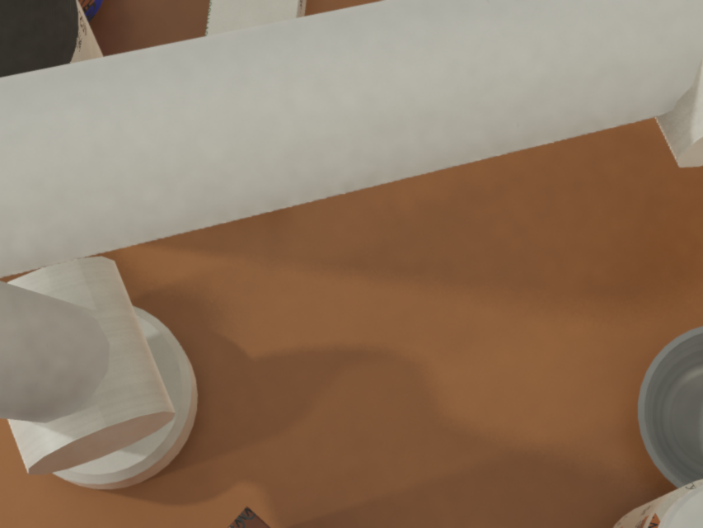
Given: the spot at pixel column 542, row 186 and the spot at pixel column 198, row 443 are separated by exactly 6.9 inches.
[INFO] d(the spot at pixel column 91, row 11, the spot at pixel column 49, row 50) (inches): 6.3
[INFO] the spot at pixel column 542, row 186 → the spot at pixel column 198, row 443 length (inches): 6.9
